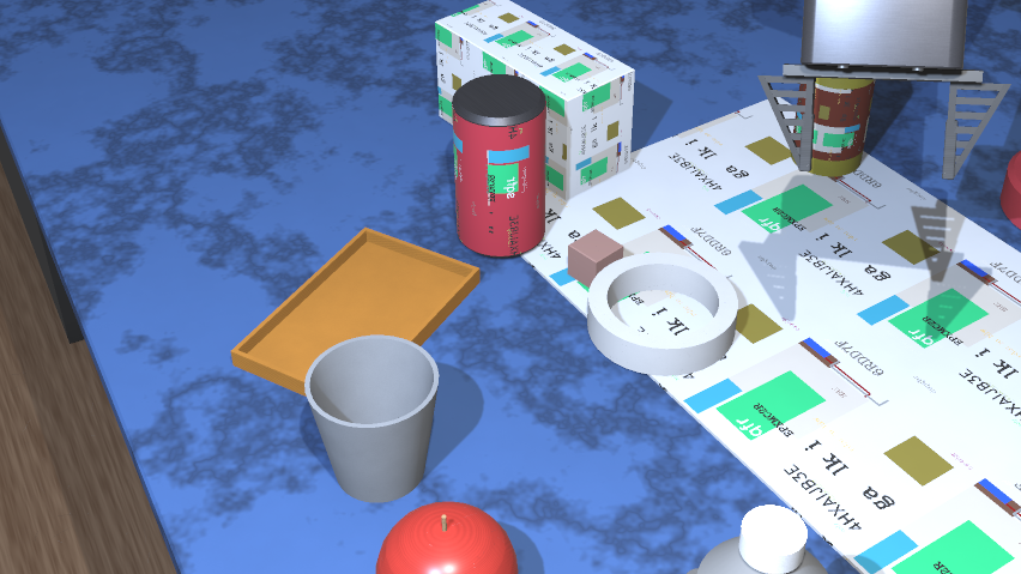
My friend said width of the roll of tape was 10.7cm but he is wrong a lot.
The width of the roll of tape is 9.9cm.
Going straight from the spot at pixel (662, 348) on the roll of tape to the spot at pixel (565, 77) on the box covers 24.5cm.
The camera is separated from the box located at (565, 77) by 104cm.
